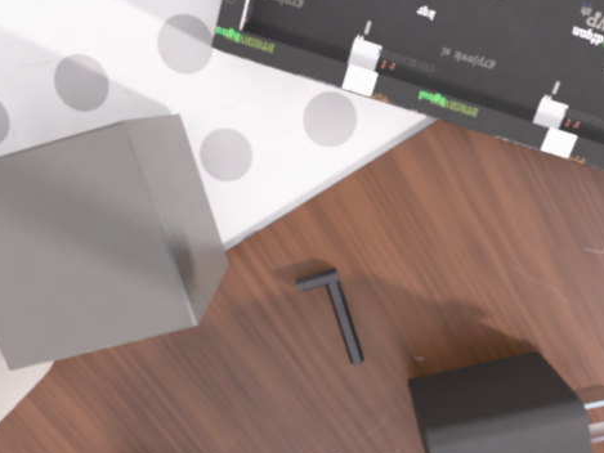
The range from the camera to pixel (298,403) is 0.188 meters.
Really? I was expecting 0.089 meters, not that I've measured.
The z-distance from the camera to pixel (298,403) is 0.188 meters.
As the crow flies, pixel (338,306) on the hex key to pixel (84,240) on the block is 0.085 meters.
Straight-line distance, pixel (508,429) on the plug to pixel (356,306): 0.06 meters.
